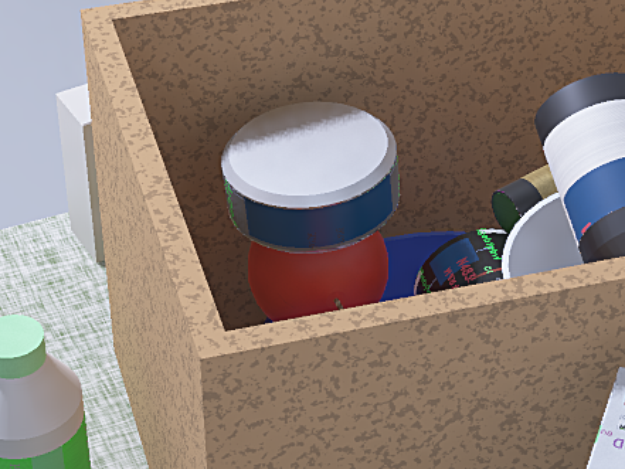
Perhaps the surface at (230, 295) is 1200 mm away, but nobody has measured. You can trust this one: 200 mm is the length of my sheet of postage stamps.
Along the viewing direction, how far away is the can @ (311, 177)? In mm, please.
933 mm.
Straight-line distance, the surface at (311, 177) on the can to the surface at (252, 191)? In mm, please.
28 mm.
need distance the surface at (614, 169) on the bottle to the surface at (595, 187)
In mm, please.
12 mm.
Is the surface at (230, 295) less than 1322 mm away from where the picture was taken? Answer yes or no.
Yes.
